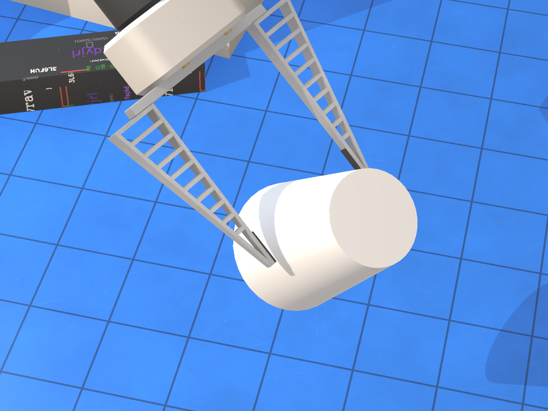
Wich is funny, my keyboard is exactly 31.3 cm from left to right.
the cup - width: 7 cm.
